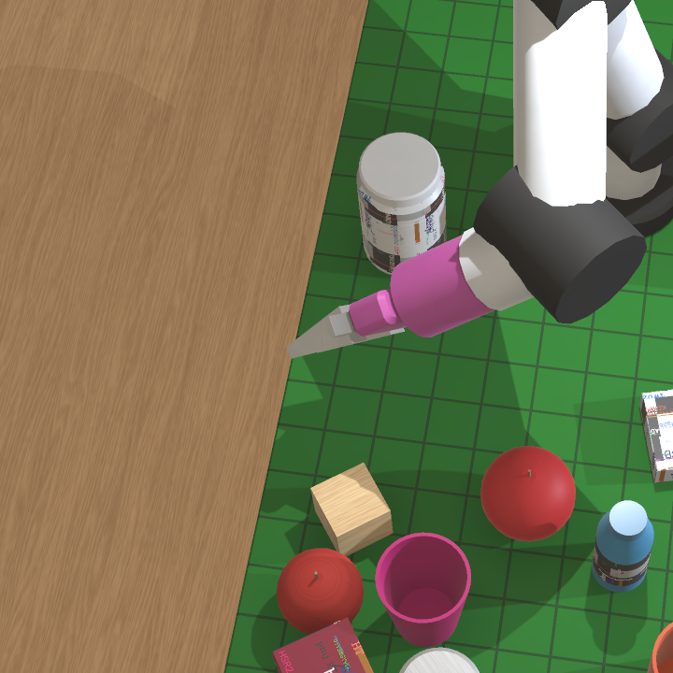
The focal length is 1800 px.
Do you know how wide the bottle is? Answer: 0.04 m.
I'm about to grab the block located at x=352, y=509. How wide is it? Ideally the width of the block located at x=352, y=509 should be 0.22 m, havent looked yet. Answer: 0.05 m.
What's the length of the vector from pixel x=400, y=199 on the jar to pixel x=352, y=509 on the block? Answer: 0.27 m.
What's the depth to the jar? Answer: 1.54 m.
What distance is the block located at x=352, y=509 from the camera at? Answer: 1.49 m.
